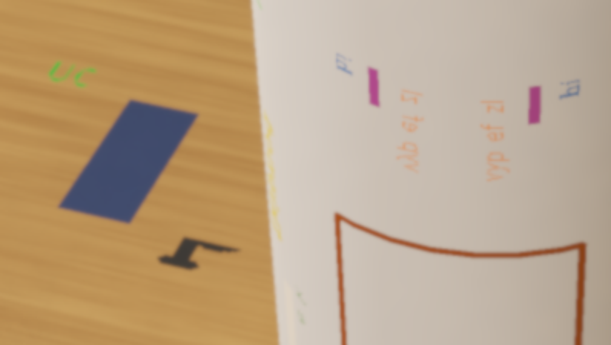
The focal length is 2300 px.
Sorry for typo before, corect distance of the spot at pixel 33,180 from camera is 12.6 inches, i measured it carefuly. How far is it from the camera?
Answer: You said it's 12.6 inches.
